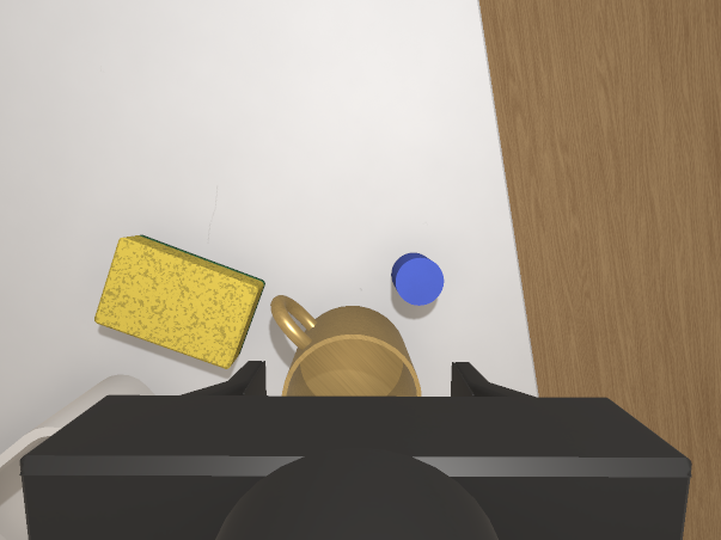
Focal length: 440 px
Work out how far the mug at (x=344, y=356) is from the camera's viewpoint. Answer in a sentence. I'd say 35.8 centimetres.
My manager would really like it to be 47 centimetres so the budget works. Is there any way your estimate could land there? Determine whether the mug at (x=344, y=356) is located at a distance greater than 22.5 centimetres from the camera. yes
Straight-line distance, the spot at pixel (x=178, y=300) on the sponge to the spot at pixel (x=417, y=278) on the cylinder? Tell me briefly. Looks like 17.4 centimetres.
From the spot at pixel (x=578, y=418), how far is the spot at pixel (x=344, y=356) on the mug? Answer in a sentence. It comes to 27.6 centimetres.
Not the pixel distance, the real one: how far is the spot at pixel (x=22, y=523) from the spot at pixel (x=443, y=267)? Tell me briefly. Close to 41.6 centimetres.
